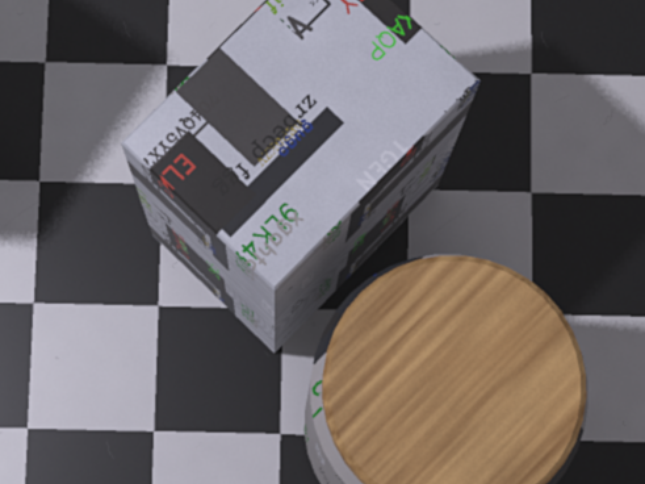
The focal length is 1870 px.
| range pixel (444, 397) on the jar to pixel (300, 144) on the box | 8.9 cm |
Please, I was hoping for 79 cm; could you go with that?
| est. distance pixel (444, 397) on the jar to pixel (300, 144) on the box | 8.9 cm |
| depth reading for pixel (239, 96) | 57.9 cm |
